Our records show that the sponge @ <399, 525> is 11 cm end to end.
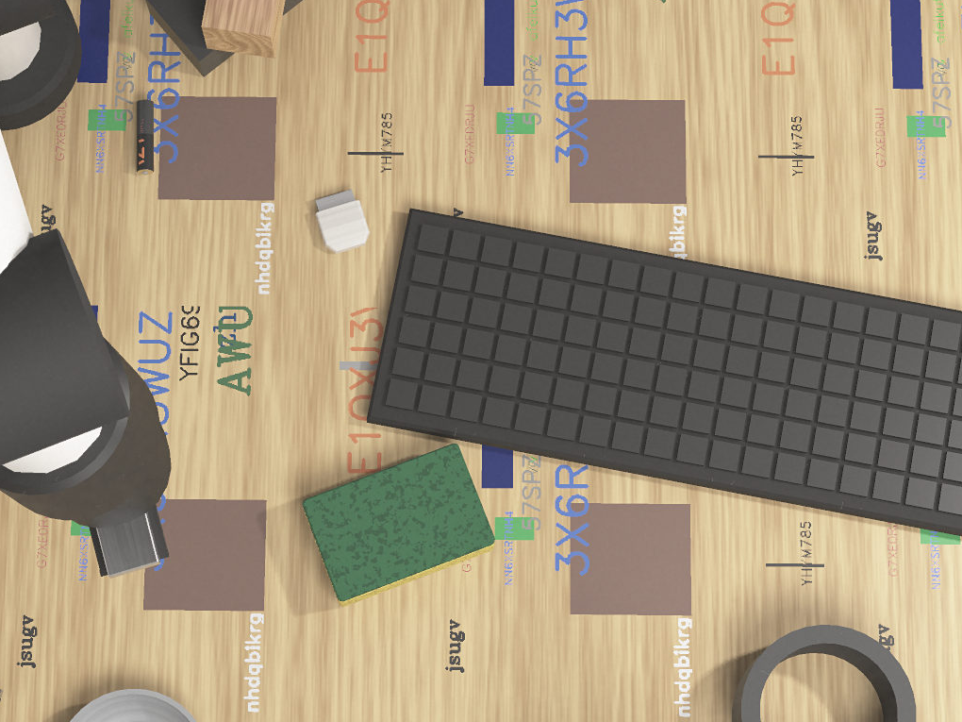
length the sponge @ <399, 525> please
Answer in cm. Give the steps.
Actual size = 11.0 cm, as given
There's nothing to calculate: the length is 11.0 cm.
